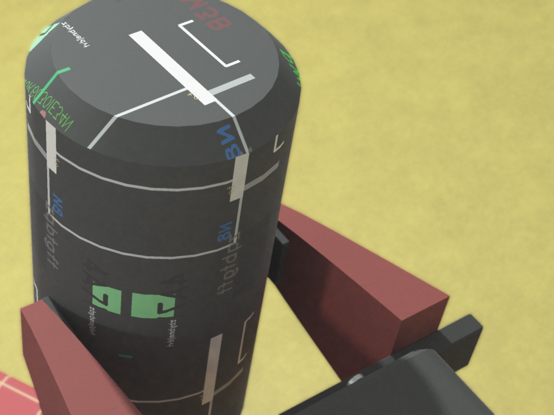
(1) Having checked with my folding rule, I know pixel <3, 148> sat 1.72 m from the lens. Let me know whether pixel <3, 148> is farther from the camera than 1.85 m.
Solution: Nope.
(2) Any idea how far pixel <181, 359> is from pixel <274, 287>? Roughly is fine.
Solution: Approximately 1.26 m.
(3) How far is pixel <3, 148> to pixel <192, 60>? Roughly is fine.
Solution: Approximately 1.57 m.
